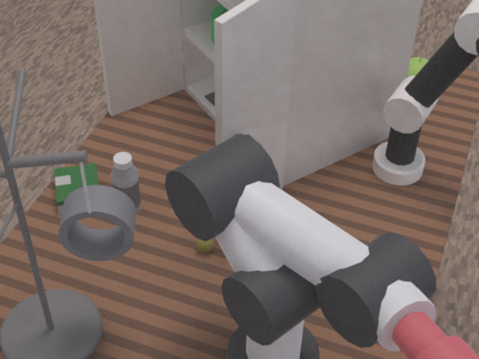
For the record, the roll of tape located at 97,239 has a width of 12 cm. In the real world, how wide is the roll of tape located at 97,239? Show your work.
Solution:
Actual span = 12.0 cm (from the question)
Answer: 12.0 cm
